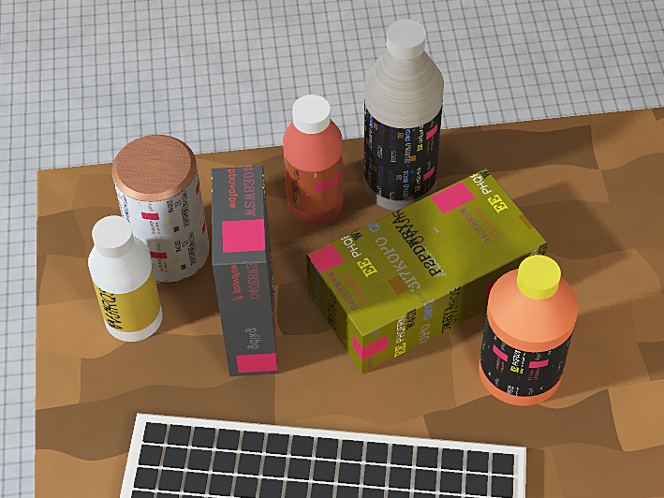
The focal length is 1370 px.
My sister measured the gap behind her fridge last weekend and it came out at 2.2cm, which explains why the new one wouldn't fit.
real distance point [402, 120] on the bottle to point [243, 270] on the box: 20.2cm
